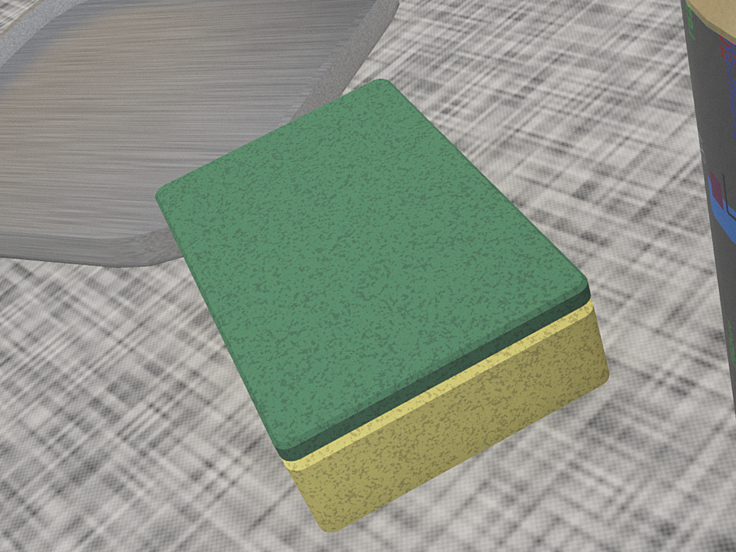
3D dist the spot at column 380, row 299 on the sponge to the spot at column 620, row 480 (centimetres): 6
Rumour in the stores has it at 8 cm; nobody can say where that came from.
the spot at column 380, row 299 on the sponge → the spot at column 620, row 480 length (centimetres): 6
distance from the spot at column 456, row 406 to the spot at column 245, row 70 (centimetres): 21
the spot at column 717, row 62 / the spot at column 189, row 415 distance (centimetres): 17
